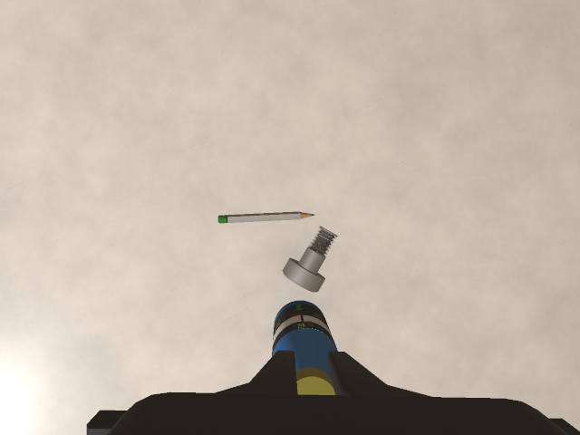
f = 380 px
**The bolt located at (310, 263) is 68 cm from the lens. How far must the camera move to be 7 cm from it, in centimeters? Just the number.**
61

